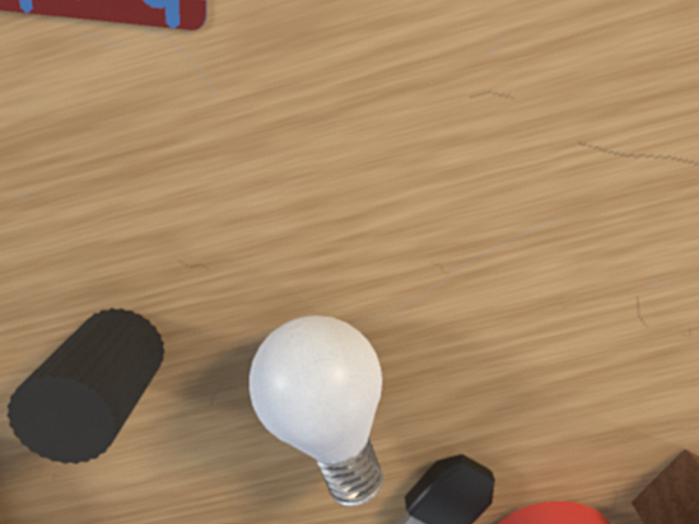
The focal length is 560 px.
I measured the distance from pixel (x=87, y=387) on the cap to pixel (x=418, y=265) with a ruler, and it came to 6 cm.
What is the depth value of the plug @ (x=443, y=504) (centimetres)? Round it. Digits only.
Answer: 12
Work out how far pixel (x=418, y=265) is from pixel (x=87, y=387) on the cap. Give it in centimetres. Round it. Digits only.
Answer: 6
